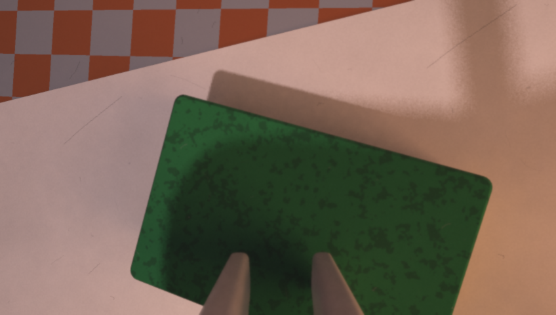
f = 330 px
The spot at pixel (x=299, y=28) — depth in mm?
132

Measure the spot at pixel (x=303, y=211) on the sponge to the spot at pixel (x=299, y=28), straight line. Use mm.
75

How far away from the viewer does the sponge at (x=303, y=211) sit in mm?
102

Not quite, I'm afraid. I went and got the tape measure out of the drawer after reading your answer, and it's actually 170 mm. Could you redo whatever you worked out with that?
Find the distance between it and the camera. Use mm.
170

